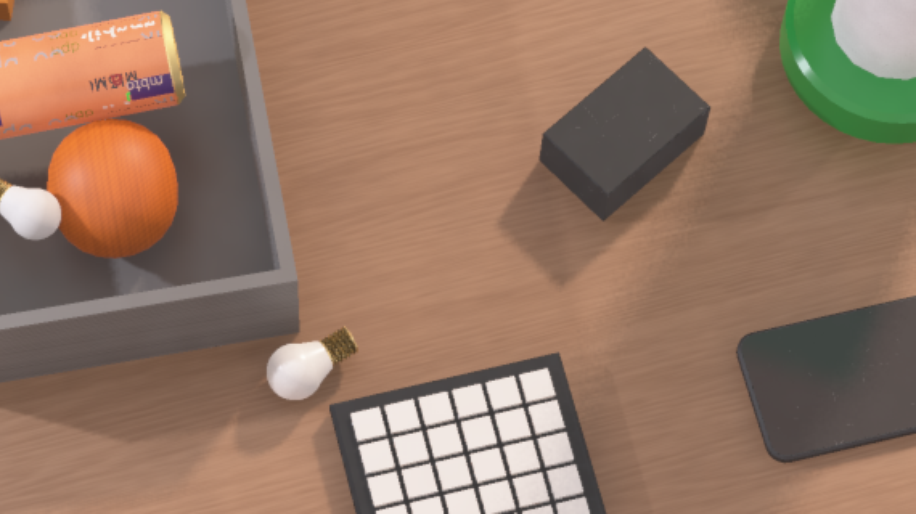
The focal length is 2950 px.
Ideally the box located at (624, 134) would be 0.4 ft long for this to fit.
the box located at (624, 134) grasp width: 0.2 ft
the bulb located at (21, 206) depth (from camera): 5.2 ft
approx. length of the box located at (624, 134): 0.3 ft
